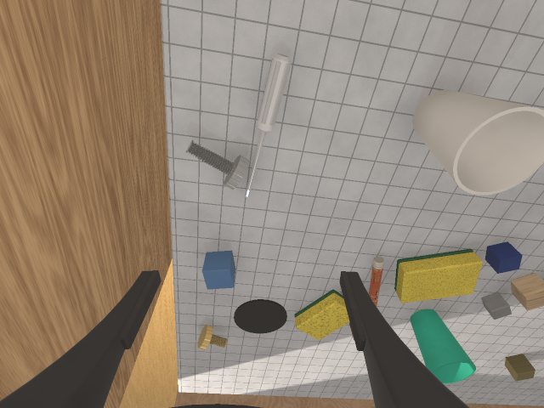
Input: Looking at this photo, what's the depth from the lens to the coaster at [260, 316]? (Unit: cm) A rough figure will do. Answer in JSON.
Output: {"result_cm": 50}
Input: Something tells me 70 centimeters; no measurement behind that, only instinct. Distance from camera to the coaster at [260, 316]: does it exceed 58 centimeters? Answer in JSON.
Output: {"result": false}
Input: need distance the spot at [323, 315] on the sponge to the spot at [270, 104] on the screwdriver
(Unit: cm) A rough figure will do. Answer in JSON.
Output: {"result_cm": 34}
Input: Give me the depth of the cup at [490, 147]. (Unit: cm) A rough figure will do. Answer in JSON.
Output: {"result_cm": 27}
